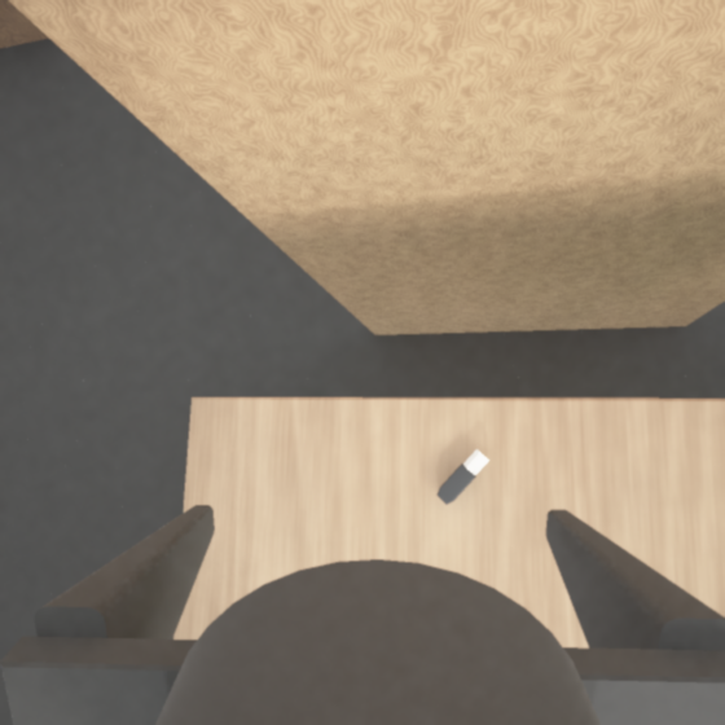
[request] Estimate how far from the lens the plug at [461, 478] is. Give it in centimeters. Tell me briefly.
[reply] Depth: 38 cm.
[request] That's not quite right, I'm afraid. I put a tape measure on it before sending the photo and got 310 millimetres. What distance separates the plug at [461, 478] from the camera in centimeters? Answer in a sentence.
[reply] The camera is 31 cm from the plug at [461, 478].
